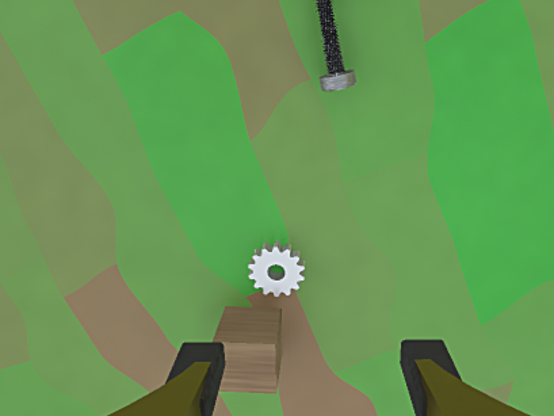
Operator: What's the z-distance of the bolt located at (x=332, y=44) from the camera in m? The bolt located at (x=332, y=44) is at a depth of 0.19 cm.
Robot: That 0.19 cm doesn't fit this picture. I'd estimate 0.192 m.
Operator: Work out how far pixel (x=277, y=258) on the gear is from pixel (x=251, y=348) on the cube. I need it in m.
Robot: 0.046 m.
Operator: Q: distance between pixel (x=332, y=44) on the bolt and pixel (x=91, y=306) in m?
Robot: 0.19 m.
